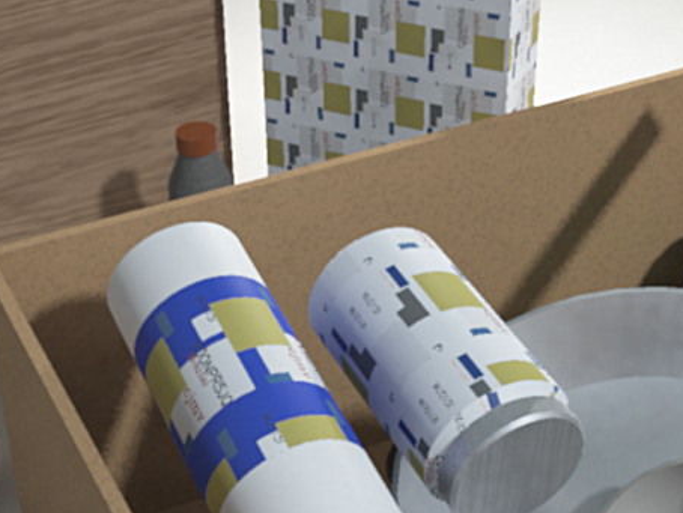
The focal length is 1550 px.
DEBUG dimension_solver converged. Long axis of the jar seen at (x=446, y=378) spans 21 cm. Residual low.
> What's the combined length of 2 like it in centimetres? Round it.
That would be 42 cm.
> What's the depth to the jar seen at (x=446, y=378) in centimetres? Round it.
It's 95 cm away.
